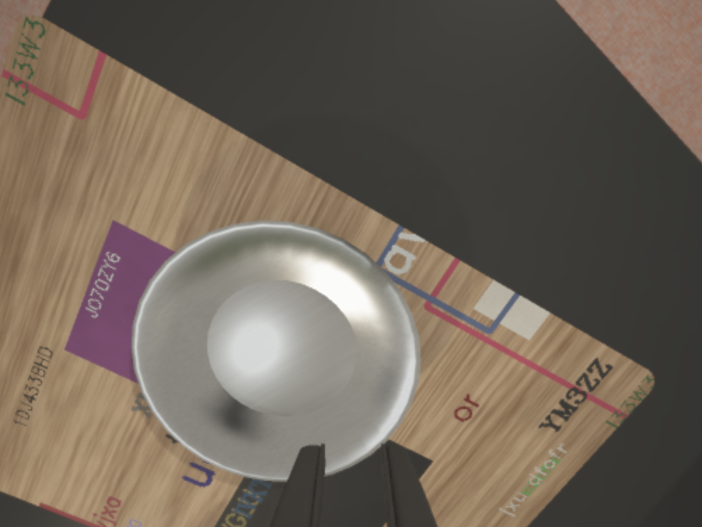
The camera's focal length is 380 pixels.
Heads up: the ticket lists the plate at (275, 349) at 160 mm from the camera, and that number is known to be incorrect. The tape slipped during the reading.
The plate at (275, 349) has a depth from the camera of 207 mm.
